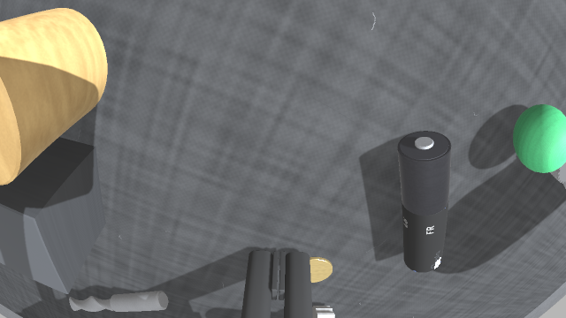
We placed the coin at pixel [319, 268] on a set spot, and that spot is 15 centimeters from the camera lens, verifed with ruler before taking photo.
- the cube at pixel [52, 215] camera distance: 8 centimeters
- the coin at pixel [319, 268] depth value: 15 centimeters
